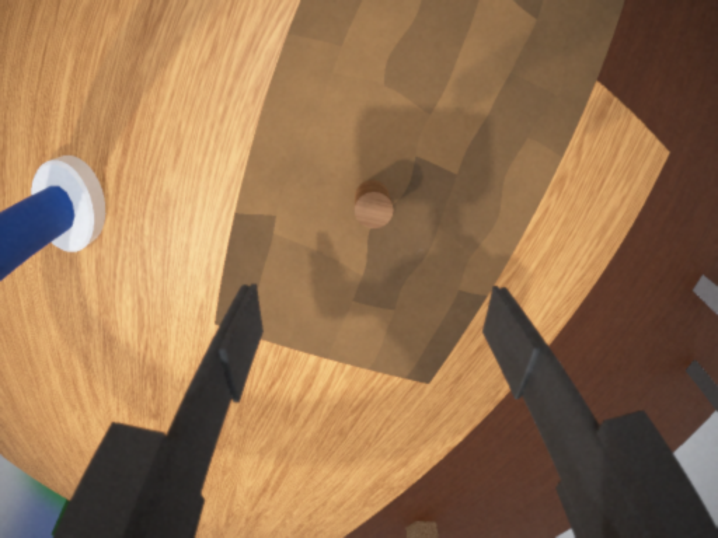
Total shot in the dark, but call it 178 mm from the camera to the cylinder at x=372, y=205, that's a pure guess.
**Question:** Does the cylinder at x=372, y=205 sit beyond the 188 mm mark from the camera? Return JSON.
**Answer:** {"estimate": true}

